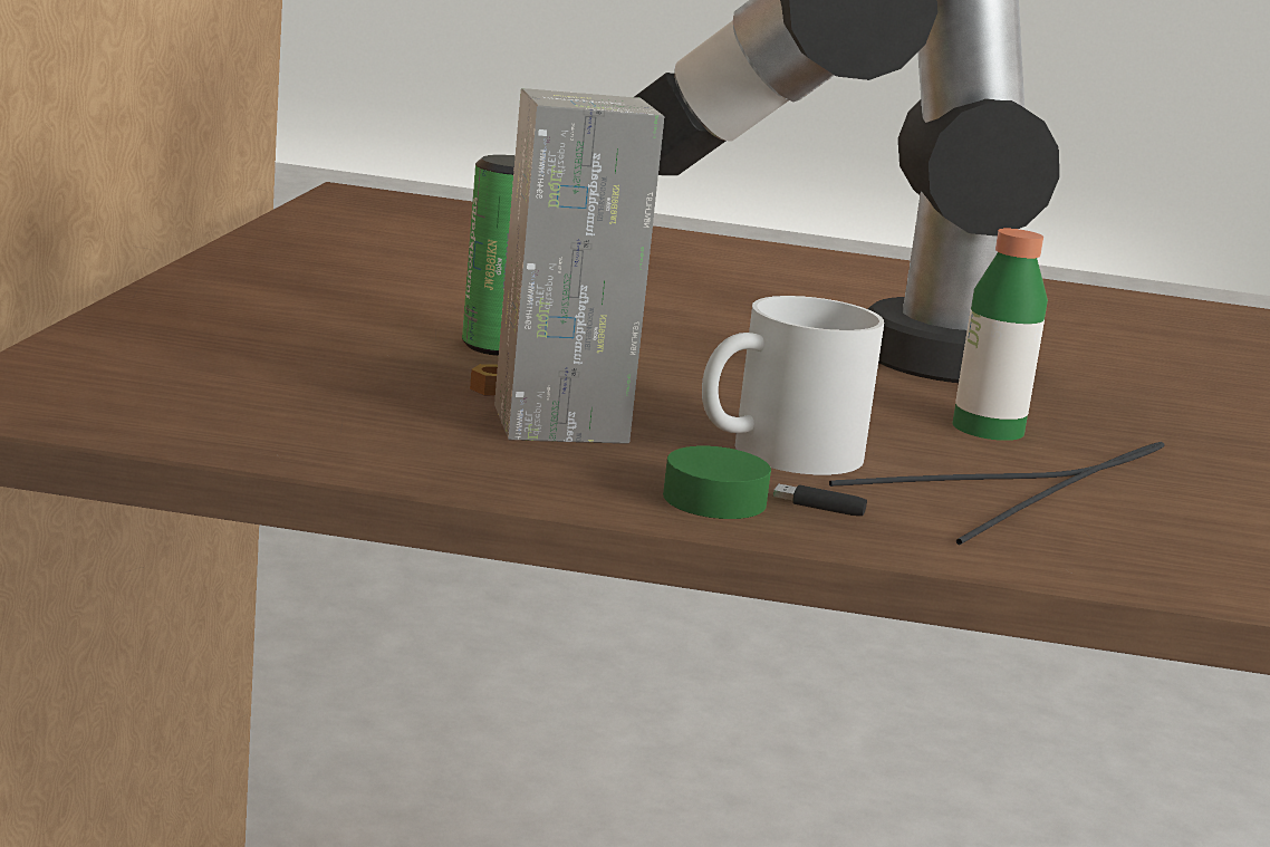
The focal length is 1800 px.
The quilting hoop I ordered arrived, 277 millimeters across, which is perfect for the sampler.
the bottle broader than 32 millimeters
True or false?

true

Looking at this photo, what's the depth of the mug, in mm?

1075 millimeters

